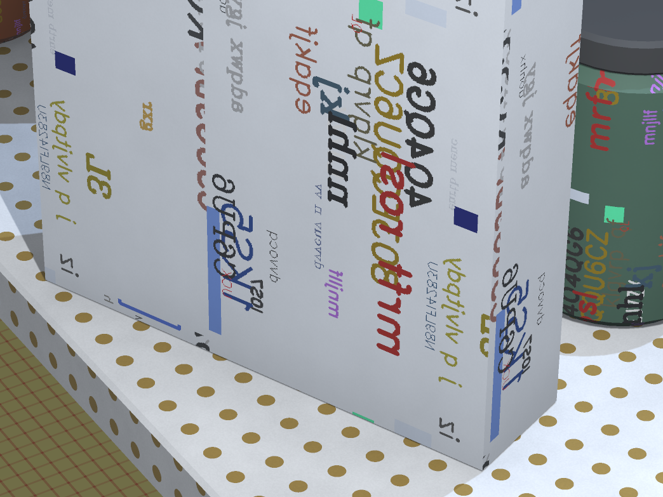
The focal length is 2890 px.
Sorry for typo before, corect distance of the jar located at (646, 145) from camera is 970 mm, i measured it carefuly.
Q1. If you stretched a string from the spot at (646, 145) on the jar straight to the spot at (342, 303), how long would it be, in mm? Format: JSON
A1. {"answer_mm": 116}

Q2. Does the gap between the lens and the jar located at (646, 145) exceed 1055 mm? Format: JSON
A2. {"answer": false}

